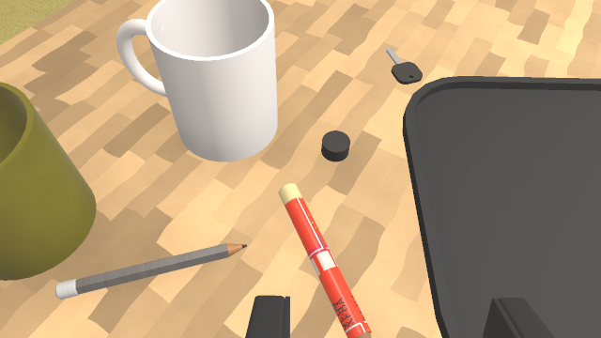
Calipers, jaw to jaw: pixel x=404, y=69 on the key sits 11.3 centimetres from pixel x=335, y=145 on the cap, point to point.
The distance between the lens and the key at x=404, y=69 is 36.4 centimetres.
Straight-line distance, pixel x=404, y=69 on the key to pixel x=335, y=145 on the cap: 11.3 centimetres.
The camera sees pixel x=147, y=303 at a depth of 24.5 centimetres.
